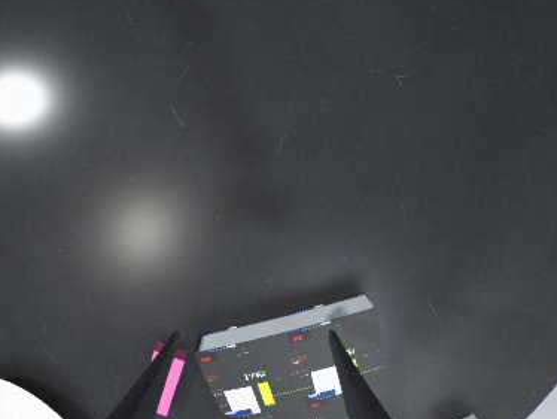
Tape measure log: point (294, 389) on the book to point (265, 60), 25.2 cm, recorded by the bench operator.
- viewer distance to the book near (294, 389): 25 cm
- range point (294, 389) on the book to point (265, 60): 25.2 cm
